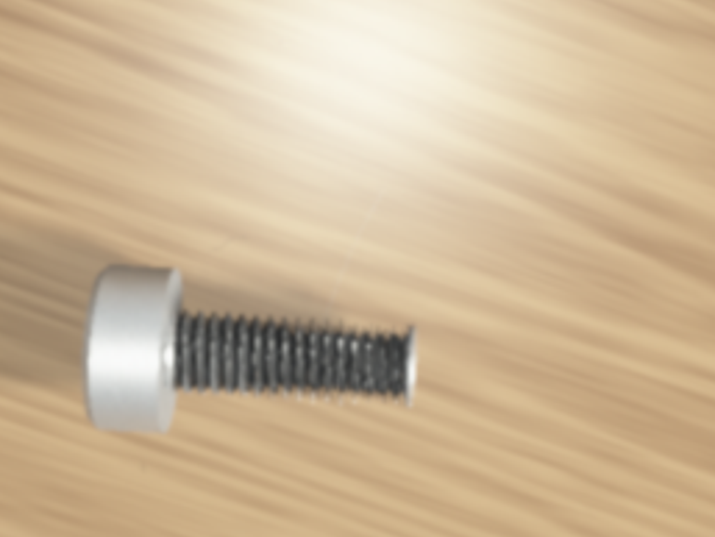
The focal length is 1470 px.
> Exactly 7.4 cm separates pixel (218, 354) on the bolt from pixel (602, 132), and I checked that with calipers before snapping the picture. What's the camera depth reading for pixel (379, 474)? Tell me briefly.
Relative to the camera, pixel (379, 474) sits at a depth of 26 cm.
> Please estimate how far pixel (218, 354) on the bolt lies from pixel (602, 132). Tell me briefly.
Going straight from pixel (218, 354) on the bolt to pixel (602, 132) covers 7.4 cm.
